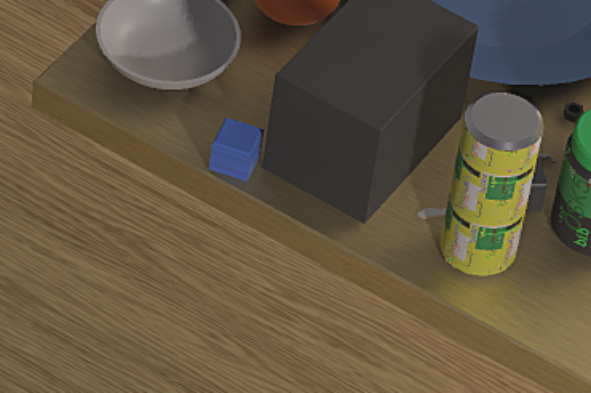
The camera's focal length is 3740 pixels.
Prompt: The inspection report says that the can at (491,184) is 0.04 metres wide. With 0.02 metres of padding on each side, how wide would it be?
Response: That would be 0.08 metres.

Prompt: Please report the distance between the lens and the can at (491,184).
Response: The camera is 1.9 metres from the can at (491,184).

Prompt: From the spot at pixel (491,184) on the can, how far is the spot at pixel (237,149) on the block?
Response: It comes to 0.15 metres.

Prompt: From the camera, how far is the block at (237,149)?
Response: The camera is 1.96 metres from the block at (237,149).

